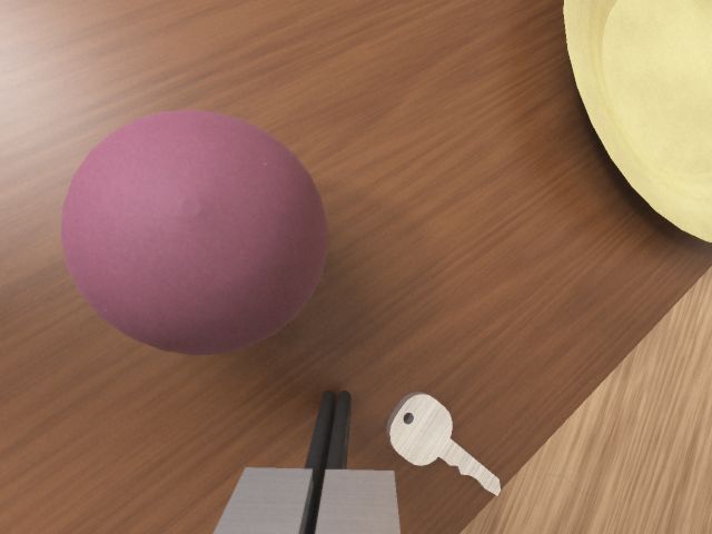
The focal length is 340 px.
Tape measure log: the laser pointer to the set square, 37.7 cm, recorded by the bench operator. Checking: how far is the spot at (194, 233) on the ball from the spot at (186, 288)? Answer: around 1 cm
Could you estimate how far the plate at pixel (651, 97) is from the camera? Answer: around 16.9 cm
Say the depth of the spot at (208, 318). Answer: around 6.3 cm
